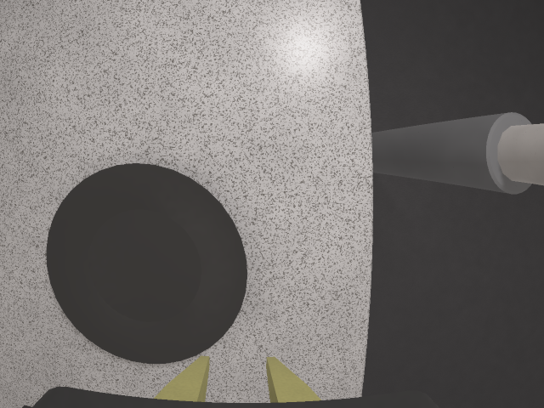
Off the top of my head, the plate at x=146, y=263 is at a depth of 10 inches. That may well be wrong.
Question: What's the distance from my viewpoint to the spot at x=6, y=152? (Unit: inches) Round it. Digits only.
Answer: 12

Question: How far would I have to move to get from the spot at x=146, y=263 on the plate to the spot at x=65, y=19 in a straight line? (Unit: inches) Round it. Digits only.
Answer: 10

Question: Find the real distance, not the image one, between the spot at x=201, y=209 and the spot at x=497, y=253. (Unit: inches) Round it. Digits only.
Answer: 48

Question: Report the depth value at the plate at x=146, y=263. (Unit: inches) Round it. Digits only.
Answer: 13

